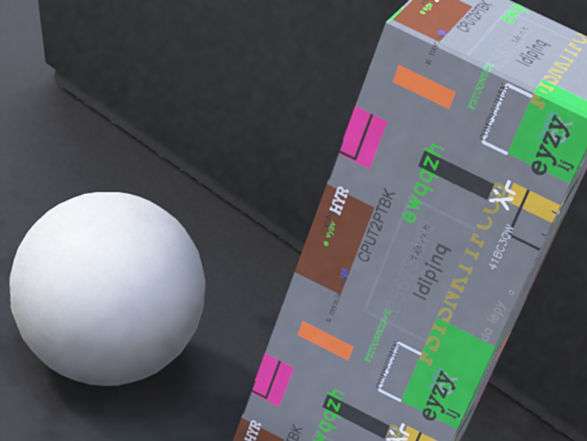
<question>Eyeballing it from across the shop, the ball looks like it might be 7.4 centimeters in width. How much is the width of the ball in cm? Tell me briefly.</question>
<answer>5.5 centimeters or so.</answer>
